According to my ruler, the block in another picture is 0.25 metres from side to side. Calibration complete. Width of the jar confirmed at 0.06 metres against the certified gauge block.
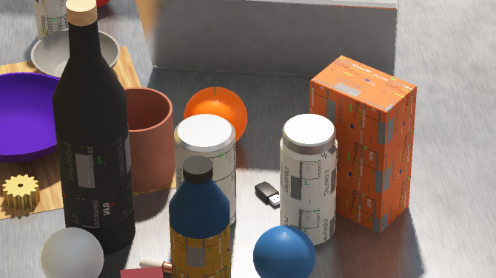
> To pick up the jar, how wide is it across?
0.06 metres
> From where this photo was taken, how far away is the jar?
1.72 metres
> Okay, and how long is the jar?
0.14 metres
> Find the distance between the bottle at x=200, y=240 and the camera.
1.64 metres
